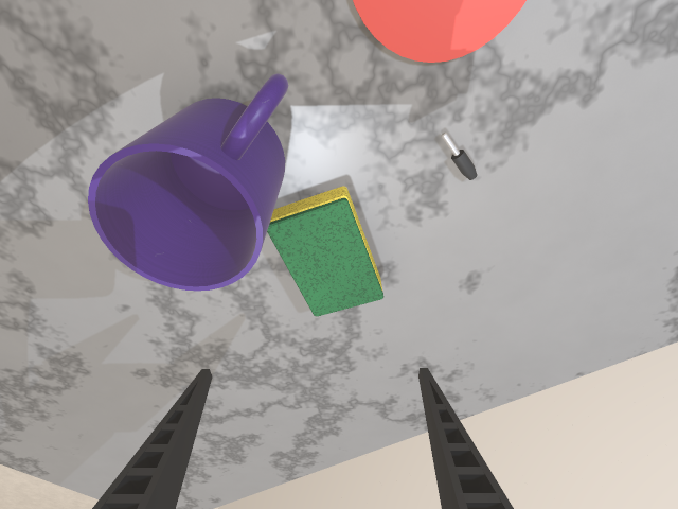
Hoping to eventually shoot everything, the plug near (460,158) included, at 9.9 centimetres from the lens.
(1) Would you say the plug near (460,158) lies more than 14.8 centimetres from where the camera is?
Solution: Yes
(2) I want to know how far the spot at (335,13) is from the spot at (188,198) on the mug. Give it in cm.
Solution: 14.8 centimetres
